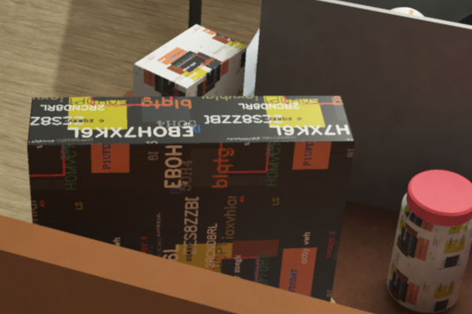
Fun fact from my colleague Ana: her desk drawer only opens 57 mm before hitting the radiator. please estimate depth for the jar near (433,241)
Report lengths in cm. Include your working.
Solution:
Actual size ~ 6.3 cm
Endpoints: (397, 232), (468, 250)
Apparent size = sqrt((468 - 397)**2 + (250 - 232)**2) = 73 px
Focal length ~ 1070 px
Distance = focal length * actual size / apparent size = 1070 * 6.3 / 73 = 92.3 cm
